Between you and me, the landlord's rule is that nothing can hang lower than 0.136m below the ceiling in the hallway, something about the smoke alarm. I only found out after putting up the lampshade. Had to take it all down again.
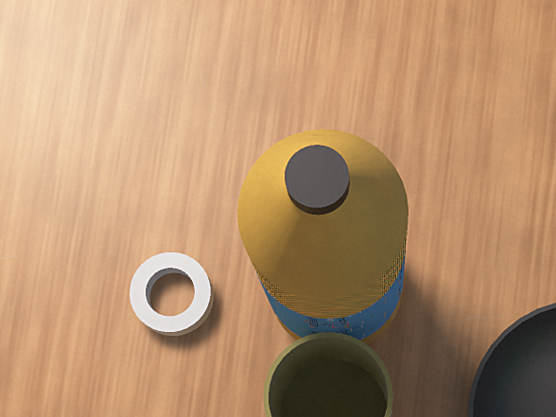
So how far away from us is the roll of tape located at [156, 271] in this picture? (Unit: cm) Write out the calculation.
Actual size ~ 5.5 cm
Edge pixels: (142, 264), (201, 323)
Apparent size = sqrt((201 - 142)**2 + (323 - 264)**2) = 83 px
Focal length ~ 1550 px
Depth = focal length * actual size / apparent size = 1550 * 5.5 / 83 = 102.7 cm
